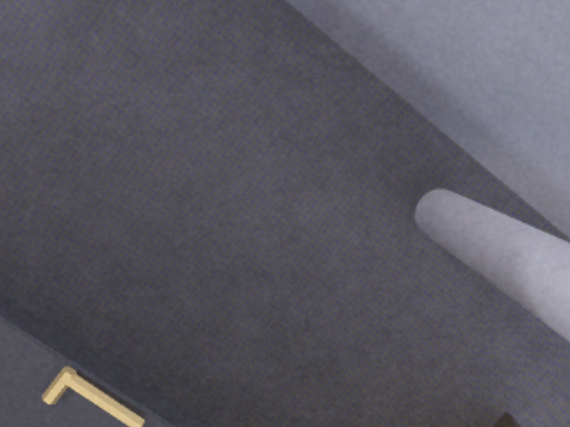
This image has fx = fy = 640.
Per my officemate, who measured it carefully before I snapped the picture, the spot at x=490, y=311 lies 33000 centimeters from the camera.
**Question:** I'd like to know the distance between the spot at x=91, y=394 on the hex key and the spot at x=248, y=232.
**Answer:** Roughly 79.5 centimeters.

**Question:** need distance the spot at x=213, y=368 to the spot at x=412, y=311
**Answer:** Roughly 39.2 centimeters.

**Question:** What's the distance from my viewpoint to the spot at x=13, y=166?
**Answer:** Roughly 110.9 centimeters.

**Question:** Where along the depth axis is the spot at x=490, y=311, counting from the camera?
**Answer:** 33000 centimeters can't be right. It looks like about 119.6 centimeters.

